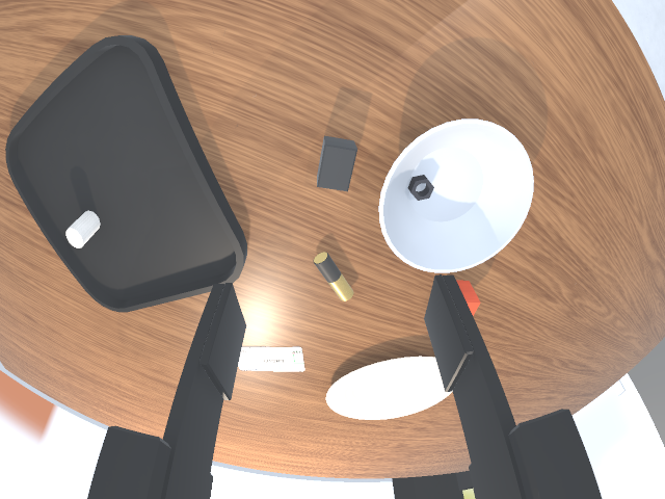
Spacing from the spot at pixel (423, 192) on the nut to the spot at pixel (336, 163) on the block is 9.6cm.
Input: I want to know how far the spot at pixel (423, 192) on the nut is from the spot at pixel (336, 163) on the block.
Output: 9.6cm.
